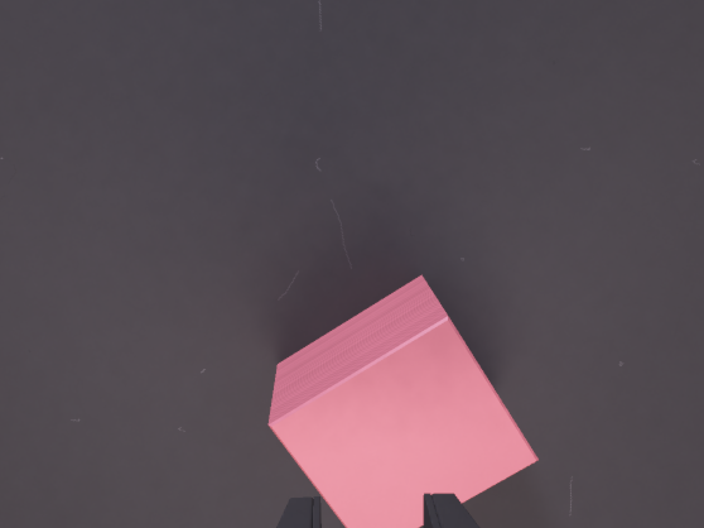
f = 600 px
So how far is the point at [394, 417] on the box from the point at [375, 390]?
1.1 cm
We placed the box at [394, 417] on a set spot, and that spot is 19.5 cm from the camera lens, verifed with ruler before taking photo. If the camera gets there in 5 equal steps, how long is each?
3.9 cm
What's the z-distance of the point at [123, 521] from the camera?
25.5 cm
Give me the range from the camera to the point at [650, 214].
23.5 cm
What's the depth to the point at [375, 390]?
19.2 cm
